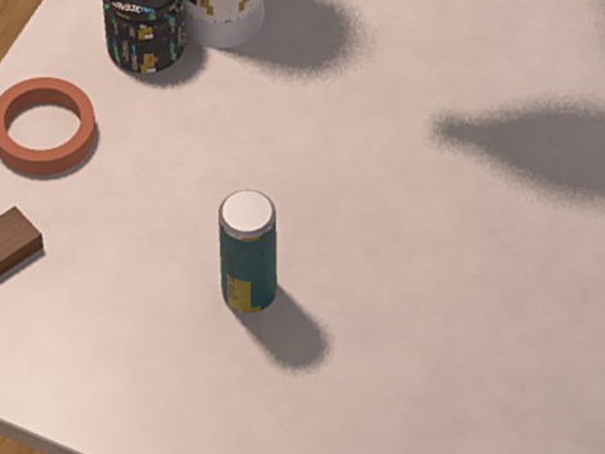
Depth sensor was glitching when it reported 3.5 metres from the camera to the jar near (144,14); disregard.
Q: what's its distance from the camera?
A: 2.98 metres
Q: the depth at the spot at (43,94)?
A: 3.03 metres
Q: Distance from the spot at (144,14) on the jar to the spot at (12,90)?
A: 0.16 metres
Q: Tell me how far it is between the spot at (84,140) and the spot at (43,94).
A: 0.08 metres
